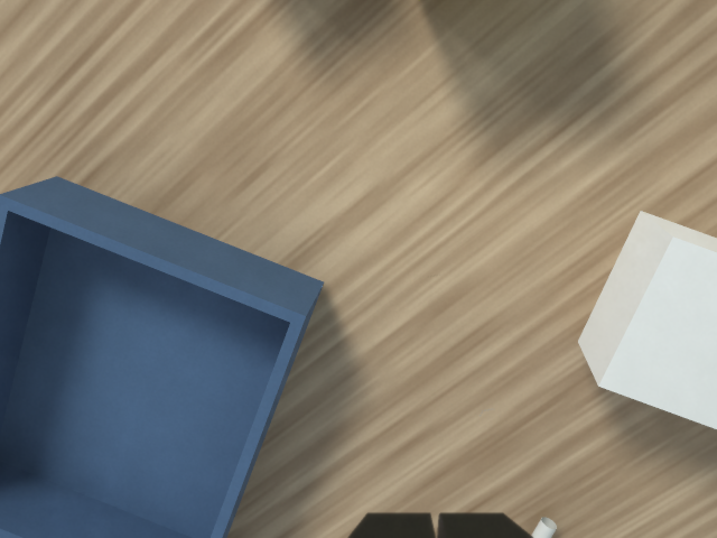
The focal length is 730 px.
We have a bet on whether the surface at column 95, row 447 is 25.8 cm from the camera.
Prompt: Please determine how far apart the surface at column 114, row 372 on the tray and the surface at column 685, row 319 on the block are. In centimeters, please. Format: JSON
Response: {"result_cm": 16.1}

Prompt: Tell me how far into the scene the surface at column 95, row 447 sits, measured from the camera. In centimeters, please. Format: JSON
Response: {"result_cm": 23.1}

